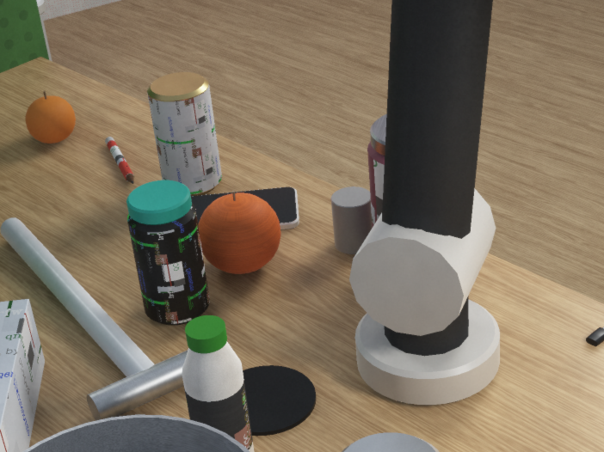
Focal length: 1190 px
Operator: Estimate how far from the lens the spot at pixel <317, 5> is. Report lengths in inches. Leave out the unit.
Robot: 149.7
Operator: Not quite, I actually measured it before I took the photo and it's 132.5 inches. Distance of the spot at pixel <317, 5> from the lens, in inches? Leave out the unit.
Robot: 132.5
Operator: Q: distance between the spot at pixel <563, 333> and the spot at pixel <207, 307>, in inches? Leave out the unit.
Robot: 11.2
